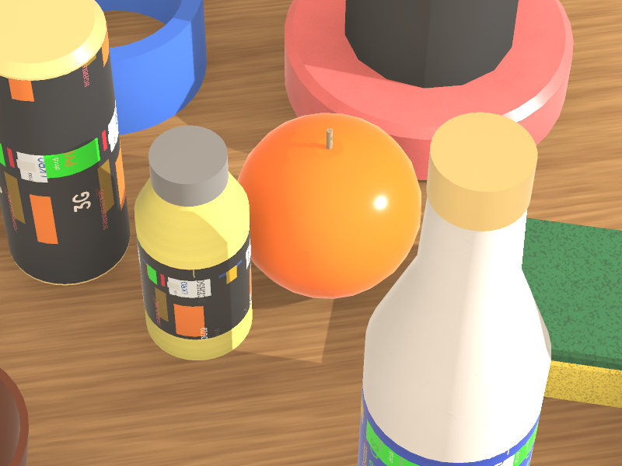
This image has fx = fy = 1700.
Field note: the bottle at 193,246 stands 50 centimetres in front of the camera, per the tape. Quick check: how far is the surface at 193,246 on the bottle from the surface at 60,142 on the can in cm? ~5.1 centimetres
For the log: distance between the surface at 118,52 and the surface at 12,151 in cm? ~8.2 centimetres
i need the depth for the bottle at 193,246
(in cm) 50 centimetres
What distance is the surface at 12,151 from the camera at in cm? ~51.1 centimetres
